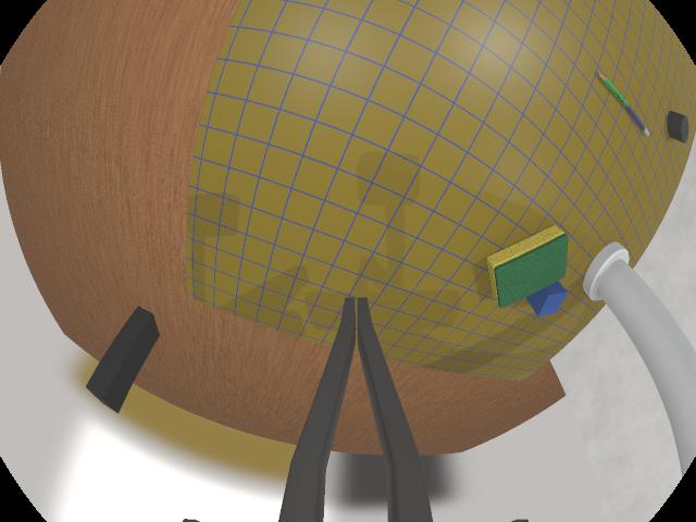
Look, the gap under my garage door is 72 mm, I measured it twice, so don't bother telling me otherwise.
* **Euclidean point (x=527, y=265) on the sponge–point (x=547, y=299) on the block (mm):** 60
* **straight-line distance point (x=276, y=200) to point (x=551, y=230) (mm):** 261
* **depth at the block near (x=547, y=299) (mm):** 205
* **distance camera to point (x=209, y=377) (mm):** 2056
